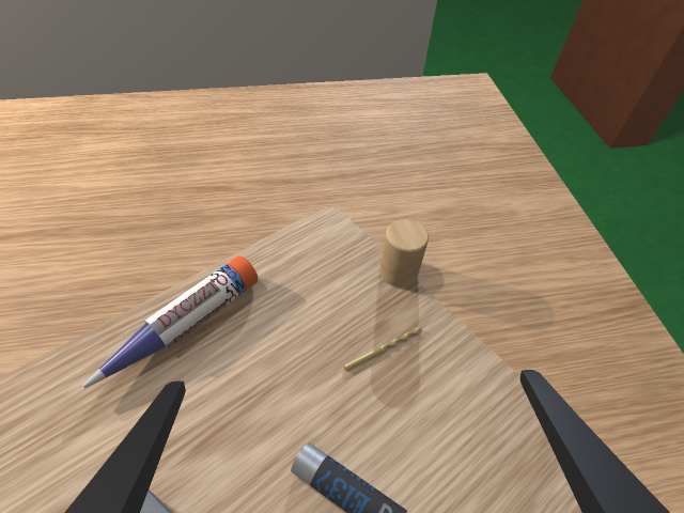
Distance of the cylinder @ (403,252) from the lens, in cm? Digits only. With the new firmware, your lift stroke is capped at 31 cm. 25.2
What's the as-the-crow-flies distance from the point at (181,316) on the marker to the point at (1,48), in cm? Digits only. 47.5
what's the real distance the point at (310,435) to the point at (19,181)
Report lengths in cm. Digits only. 26.3
